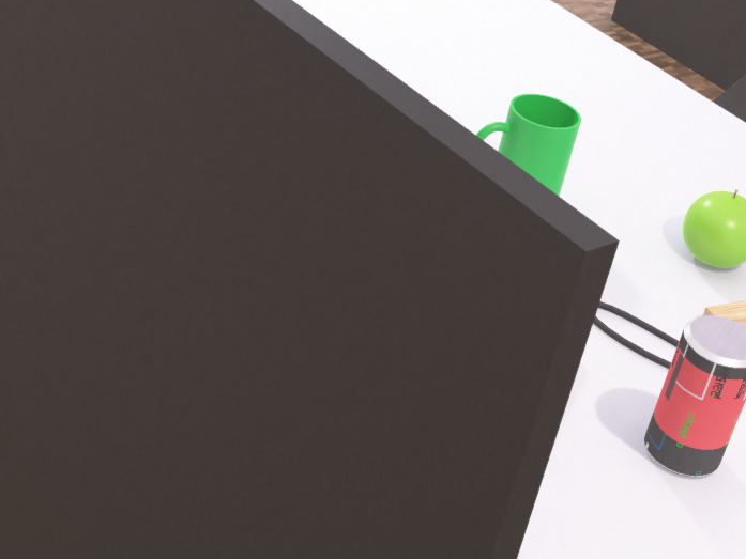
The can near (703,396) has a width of 64mm.
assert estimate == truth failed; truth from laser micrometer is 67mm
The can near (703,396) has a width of 67mm.
